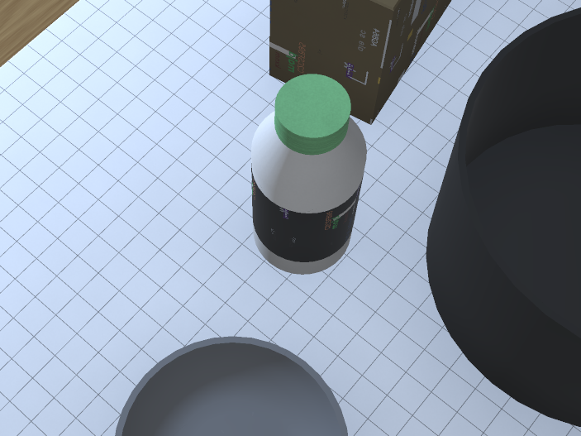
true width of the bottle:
1.9 inches
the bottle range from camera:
14.6 inches
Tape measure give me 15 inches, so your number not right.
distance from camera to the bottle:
15 inches
